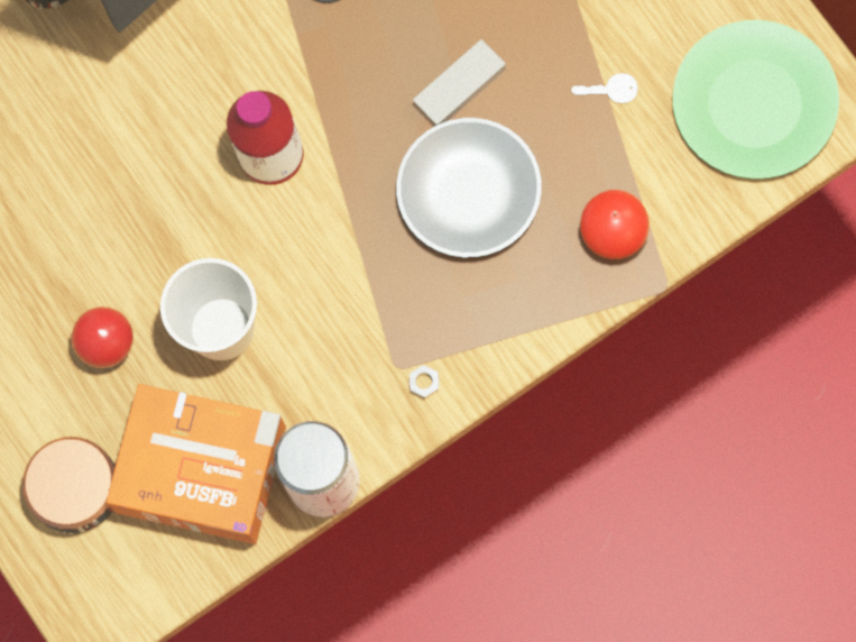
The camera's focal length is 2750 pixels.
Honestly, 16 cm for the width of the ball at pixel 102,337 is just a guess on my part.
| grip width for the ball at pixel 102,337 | 6 cm |
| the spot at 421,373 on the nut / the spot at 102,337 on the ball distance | 29 cm |
